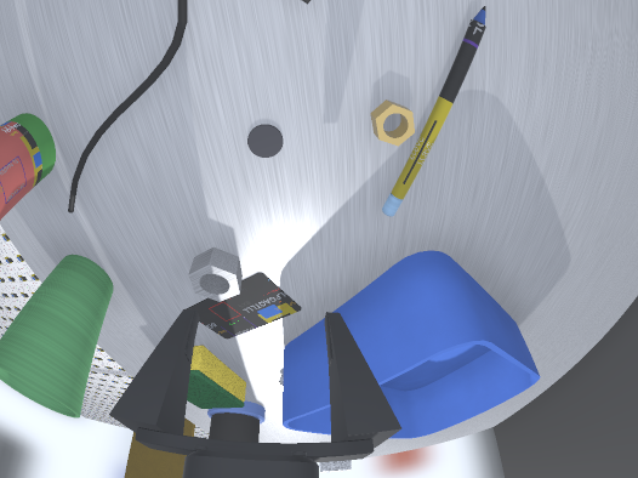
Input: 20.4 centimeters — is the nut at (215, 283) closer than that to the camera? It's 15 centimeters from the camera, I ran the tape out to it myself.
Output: yes
